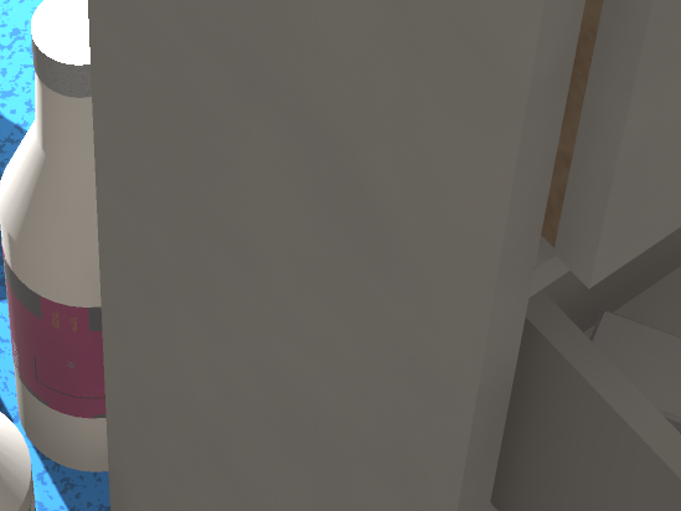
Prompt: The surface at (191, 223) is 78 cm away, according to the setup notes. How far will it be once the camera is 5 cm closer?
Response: 73 cm

